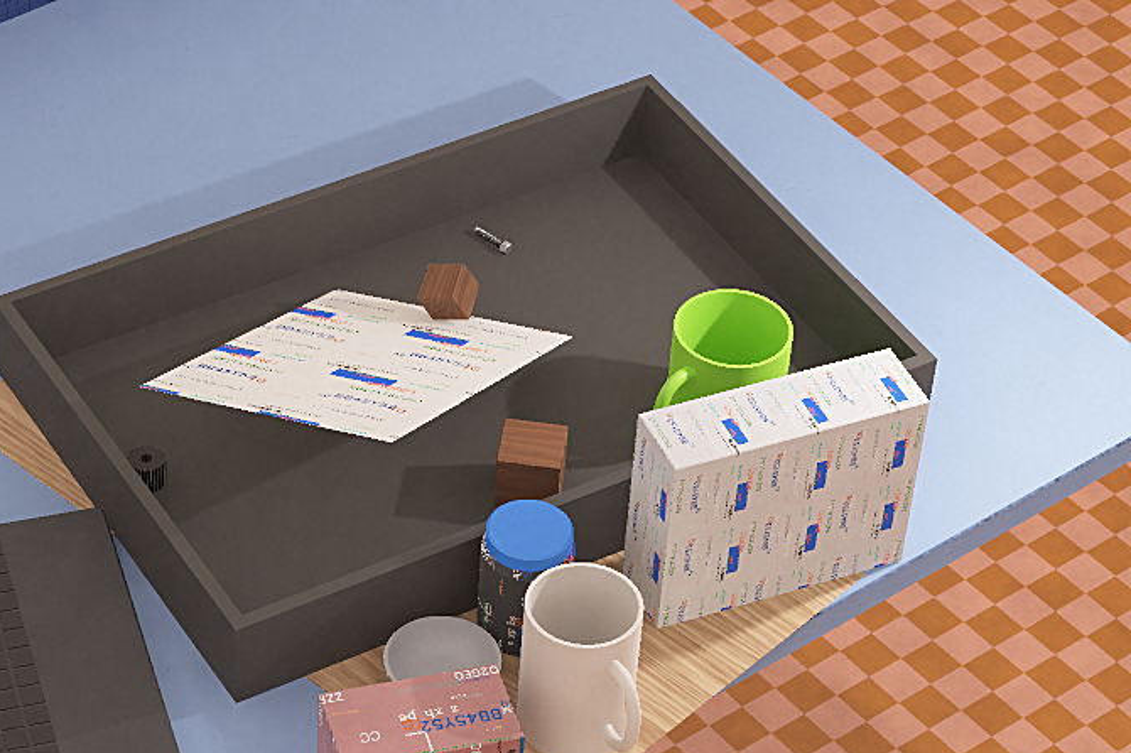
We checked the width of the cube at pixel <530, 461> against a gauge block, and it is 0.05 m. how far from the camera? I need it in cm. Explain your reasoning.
Physical size ≈ 5.0 cm (from the question)
Edges: (496, 461), (564, 467)
Apparent size = √((564 - 496)² + (467 - 461)²) = 68 px
Focal length ≈ 3500 px
Depth = focal length · physical size / apparent size = 3500 · 5.0 / 68 = 257.4 cm
